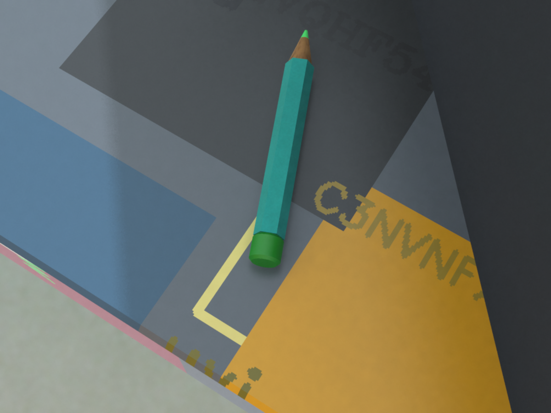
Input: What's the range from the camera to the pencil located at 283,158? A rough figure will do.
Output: approx. 11 inches
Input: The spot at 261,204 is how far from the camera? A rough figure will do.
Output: approx. 11 inches
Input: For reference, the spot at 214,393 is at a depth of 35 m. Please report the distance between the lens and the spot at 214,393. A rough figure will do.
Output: About 35 inches, going by the photo. Is 35 m a typo?
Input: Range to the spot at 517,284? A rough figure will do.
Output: approx. 9 inches
